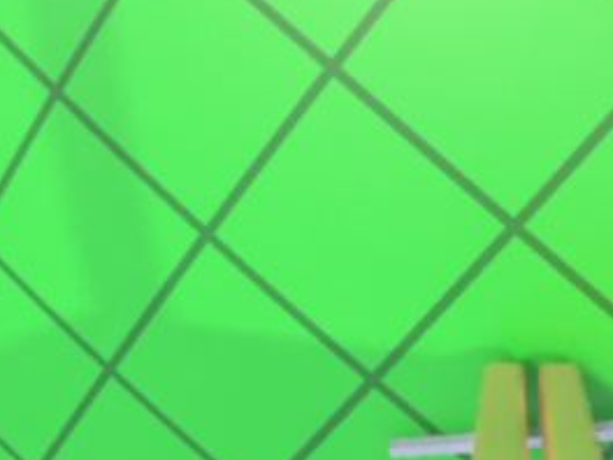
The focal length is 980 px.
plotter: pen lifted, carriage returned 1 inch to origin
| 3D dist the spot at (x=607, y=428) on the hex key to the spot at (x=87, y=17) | 5.1 inches |
